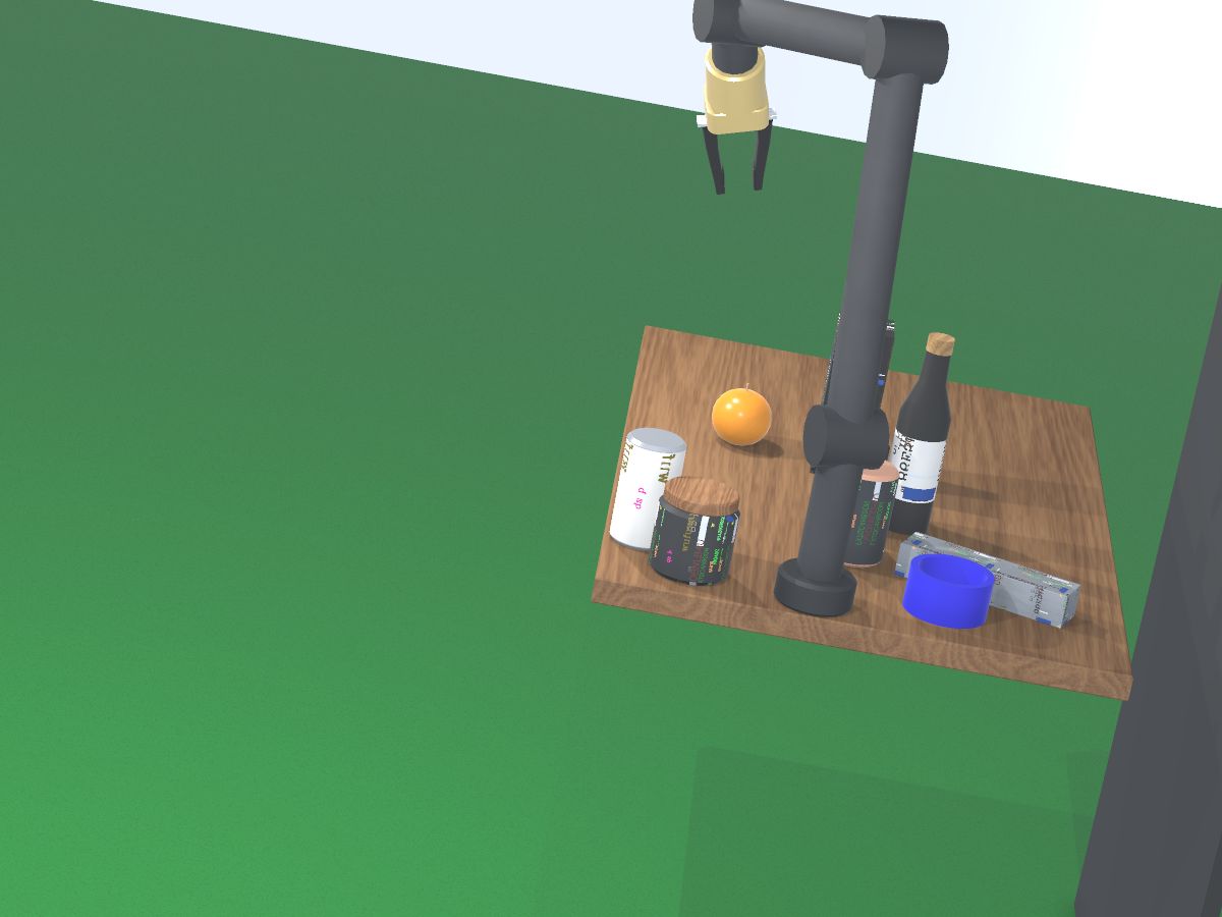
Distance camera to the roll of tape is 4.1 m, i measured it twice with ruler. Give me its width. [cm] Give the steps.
Distance from the camera ≈ 410.0 cm (from the question)
Edge pixels: (906, 581), (989, 600)
Size in the image = √((989 − 906)² + (600 − 581)²) = 85 px
Focal length ≈ 3760 px
Actual size = distance from the camera × size in the image ÷ focal length = 410.0 × 85 ÷ 3760 = 9.3 cm
